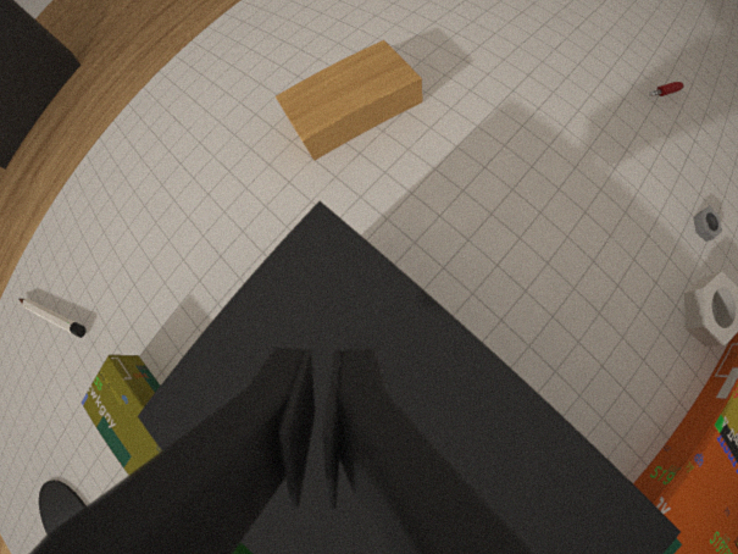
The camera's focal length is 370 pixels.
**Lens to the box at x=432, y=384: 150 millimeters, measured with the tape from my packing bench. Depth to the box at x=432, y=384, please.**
150 millimeters

